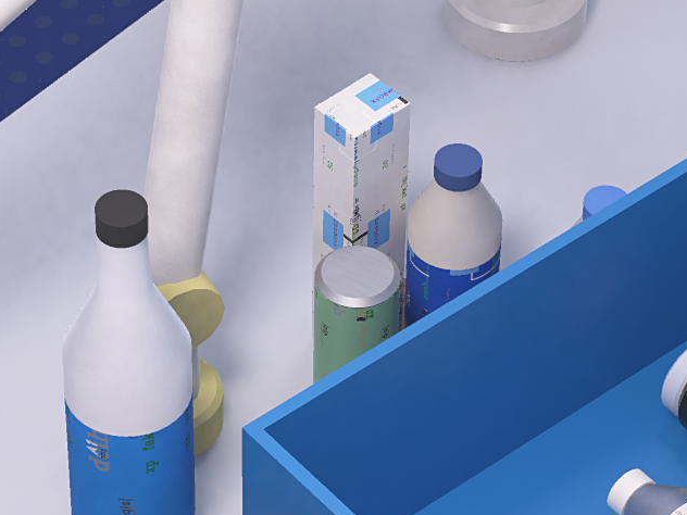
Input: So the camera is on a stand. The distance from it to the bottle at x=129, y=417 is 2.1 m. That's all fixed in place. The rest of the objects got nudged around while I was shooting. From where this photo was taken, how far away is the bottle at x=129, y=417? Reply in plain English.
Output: According to the information above, 2.1 m.
